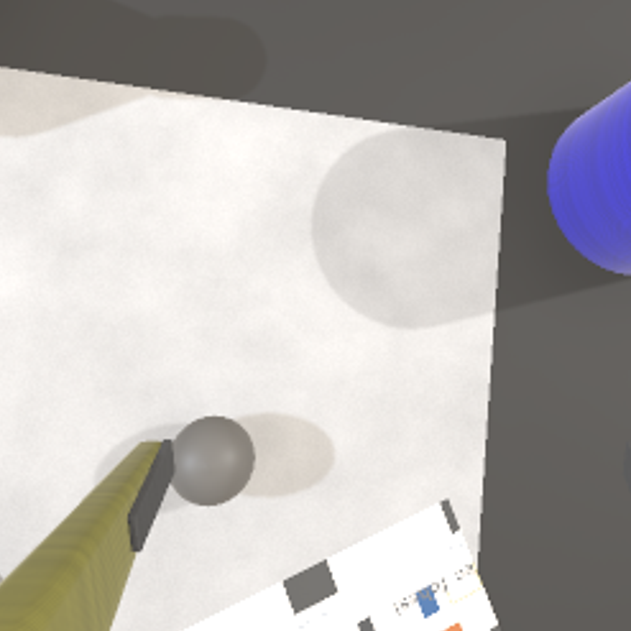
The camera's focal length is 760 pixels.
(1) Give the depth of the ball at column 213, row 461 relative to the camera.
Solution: ~10.1 in
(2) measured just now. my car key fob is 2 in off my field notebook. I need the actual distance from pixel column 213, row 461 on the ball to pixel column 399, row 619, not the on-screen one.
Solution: ~3.6 in
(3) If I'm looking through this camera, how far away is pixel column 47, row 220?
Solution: ~11.1 in
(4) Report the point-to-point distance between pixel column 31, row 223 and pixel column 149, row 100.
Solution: ~2.4 in
